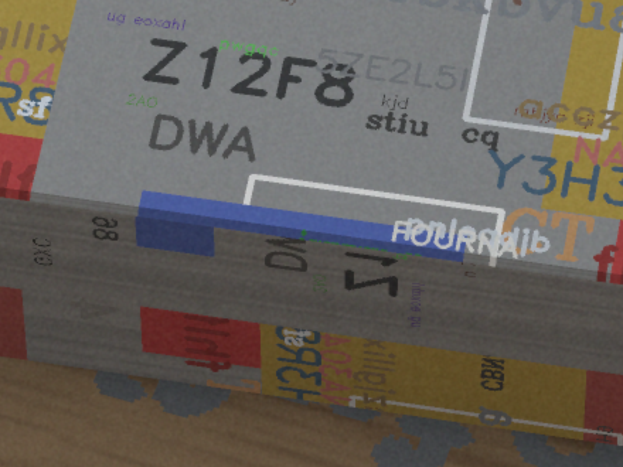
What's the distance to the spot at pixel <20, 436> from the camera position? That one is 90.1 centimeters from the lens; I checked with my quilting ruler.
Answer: 90.1 centimeters
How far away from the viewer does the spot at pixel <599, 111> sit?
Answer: 88 centimeters
